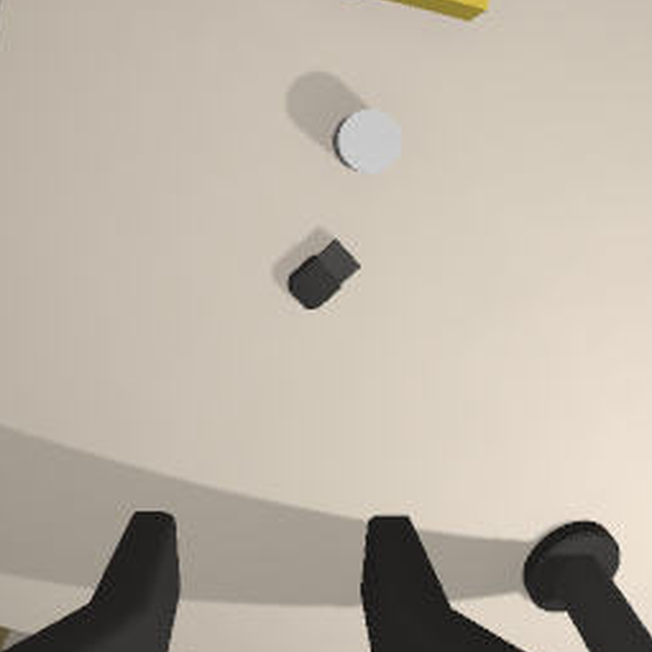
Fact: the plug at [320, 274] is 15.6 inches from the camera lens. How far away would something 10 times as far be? 156 inches
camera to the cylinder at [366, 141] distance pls 14 inches
